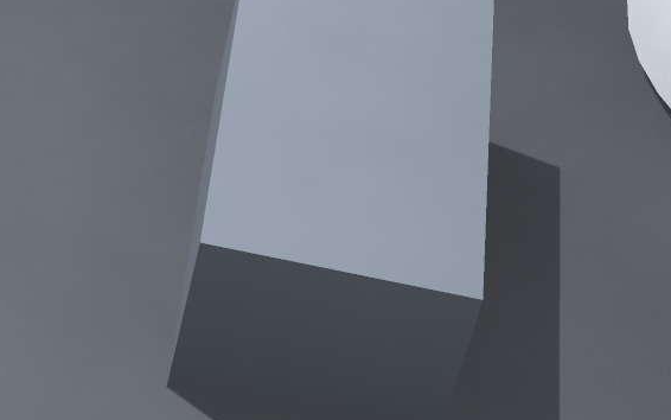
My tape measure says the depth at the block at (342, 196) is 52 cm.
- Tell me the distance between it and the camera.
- The camera is separated from the block at (342, 196) by 52 cm.
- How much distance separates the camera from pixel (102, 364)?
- Measured from the camera, pixel (102, 364) is 52 cm away.
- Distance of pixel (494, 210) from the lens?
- The depth of pixel (494, 210) is 59 cm.
